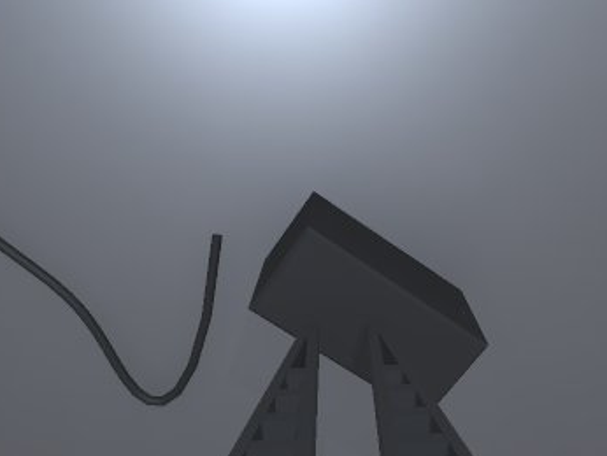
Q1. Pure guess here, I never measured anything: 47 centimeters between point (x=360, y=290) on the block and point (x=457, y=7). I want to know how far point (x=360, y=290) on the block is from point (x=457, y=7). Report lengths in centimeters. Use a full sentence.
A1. The straight-line distance between point (x=360, y=290) on the block and point (x=457, y=7) is 10 centimeters.

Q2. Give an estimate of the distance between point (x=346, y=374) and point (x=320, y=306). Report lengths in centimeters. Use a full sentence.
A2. The Euclidean distance from point (x=346, y=374) to point (x=320, y=306) measures 7 centimeters.

